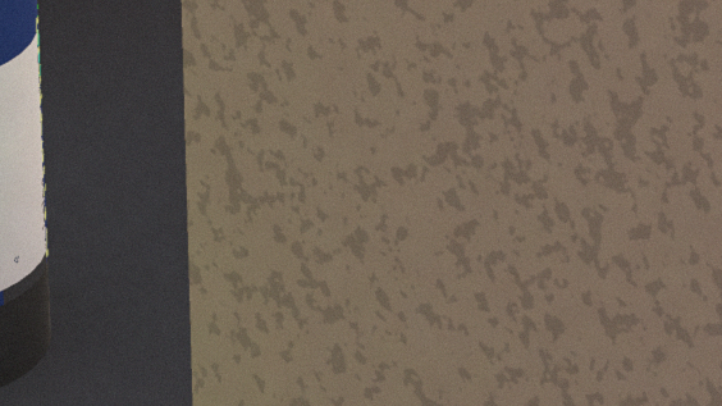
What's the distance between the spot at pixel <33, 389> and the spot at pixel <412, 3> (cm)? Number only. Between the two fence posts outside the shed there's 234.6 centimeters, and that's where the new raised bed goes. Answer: 22.7
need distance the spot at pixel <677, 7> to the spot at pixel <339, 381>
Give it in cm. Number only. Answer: 9
